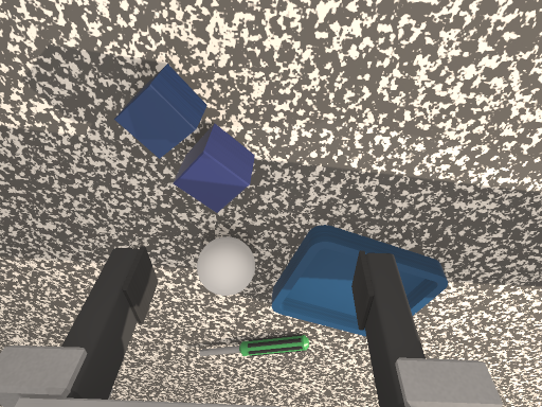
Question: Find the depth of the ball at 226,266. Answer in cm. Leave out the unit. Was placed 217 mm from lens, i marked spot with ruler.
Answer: 21.7

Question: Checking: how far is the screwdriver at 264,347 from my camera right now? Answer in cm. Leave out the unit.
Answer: 32.6

